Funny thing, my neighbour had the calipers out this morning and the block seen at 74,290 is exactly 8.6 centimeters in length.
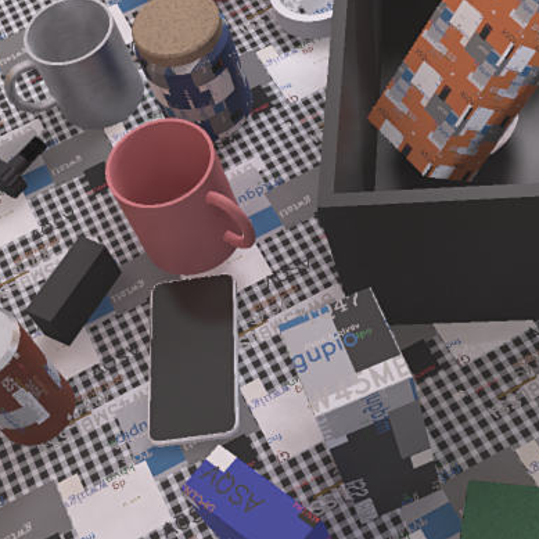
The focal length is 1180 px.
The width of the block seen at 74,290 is 4.7 centimeters.
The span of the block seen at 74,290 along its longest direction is 8.6 centimeters.
